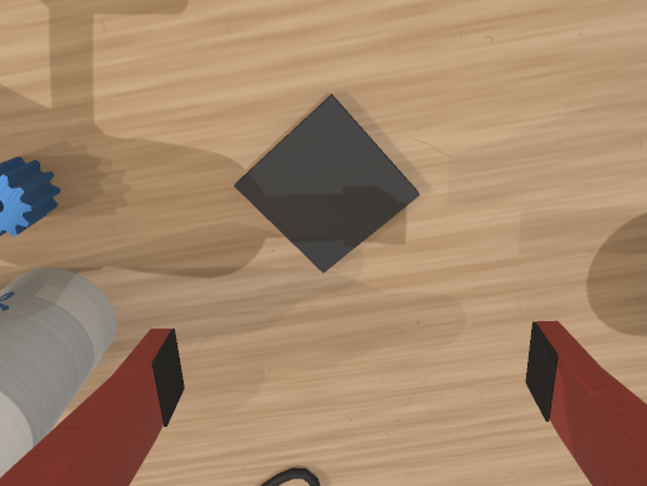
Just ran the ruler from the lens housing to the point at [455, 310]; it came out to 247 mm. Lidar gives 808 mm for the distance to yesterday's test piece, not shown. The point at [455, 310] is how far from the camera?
247 mm.
